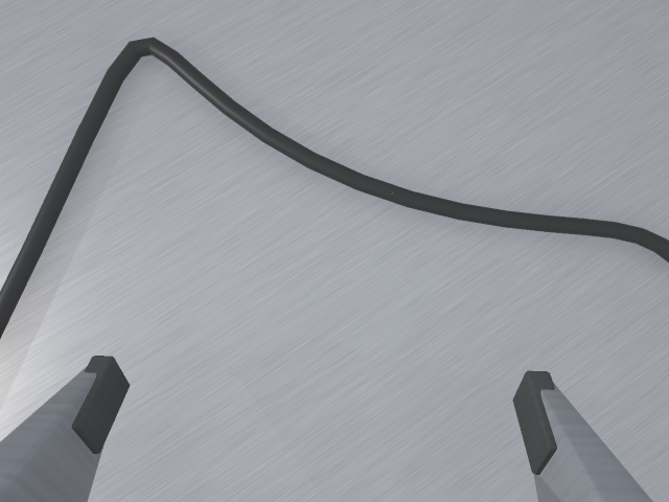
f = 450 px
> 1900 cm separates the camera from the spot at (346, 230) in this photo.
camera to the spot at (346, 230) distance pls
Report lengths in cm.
Roughly 14.7 cm. The 1900 cm figure must have the wrong number or unit.
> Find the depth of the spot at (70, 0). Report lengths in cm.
Roughly 15 cm.
